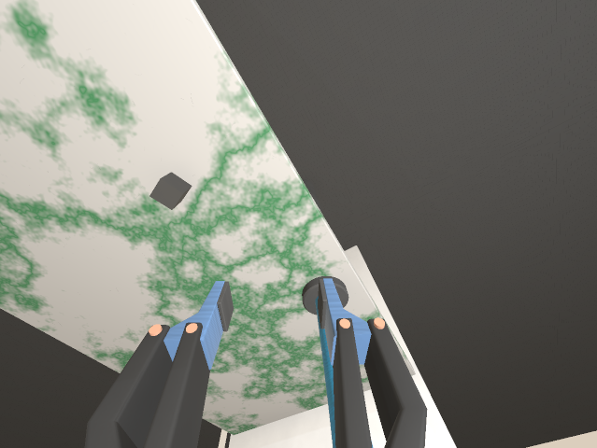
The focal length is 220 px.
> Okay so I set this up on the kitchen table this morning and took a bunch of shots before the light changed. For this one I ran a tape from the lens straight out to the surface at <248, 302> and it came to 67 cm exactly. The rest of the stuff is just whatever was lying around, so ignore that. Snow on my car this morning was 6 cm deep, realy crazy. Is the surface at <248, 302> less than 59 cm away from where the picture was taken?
No
